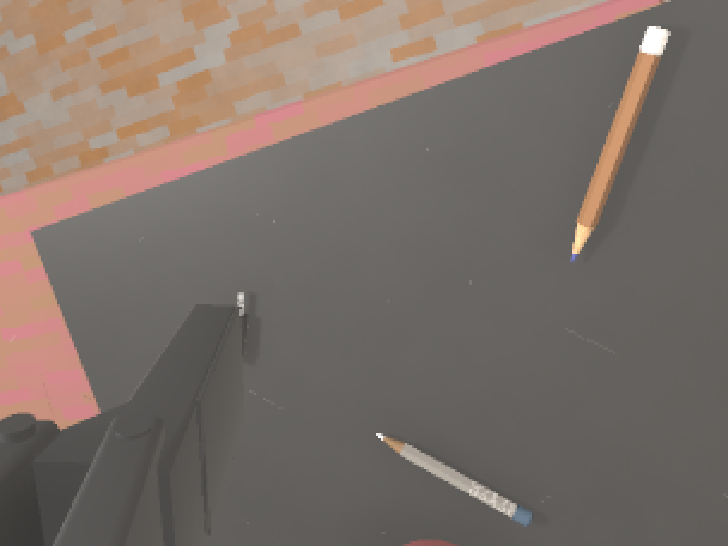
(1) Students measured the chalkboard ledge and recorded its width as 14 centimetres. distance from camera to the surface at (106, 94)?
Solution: 152.6 centimetres
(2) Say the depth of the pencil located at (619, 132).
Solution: 31.4 centimetres
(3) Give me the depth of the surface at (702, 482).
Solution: 35.6 centimetres
